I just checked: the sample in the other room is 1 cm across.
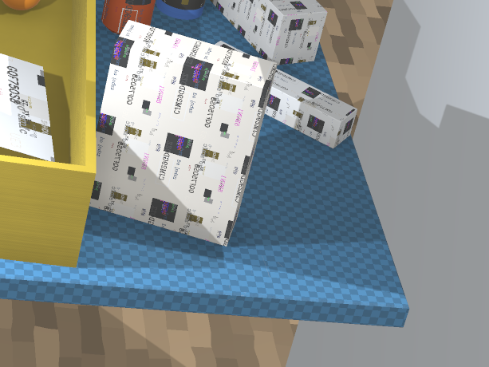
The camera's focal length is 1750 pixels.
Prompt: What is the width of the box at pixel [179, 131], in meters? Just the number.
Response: 0.17

